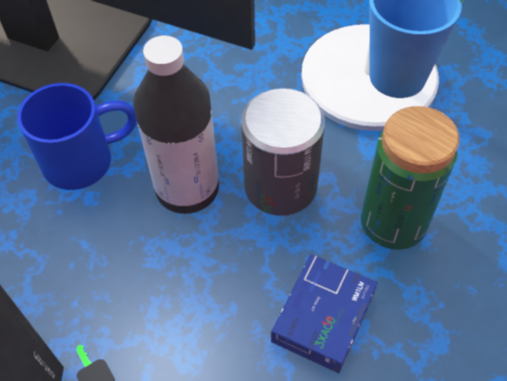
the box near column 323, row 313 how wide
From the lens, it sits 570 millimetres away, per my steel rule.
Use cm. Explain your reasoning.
Distance from the camera ≈ 57.0 cm (given)
Opposite edges: (288, 296), (359, 328)
Span in pixels = √((359 − 288)² + (328 − 296)²) = 78 px
Focal length ≈ 670 px
True span = distance from the camera × span in pixels / focal length = 57.0 × 78 / 670 = 6.6 cm
